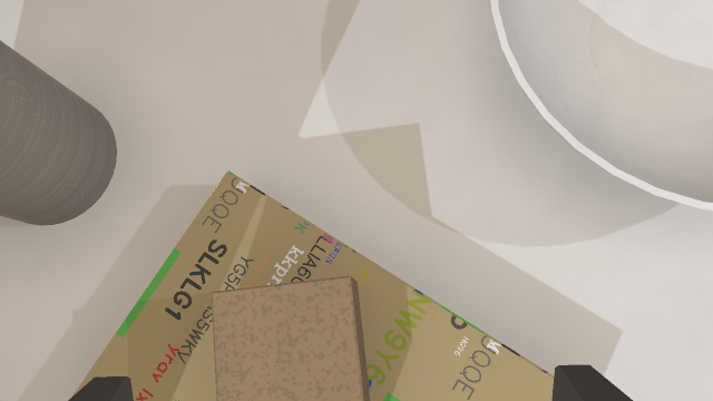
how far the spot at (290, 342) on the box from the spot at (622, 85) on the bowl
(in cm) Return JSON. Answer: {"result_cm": 20.2}
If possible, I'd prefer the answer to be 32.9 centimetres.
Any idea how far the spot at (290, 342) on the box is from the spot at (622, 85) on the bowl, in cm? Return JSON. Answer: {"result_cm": 20.2}
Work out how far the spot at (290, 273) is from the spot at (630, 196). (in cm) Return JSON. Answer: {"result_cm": 16.5}
